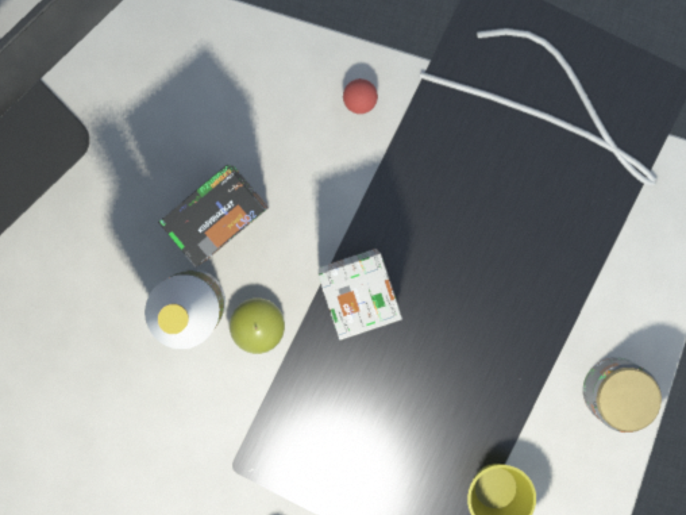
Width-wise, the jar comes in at 0.07 m.
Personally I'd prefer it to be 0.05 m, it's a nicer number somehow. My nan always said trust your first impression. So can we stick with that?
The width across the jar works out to 0.07 m.
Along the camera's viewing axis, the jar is 2.24 m out.
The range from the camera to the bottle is 2.07 m.
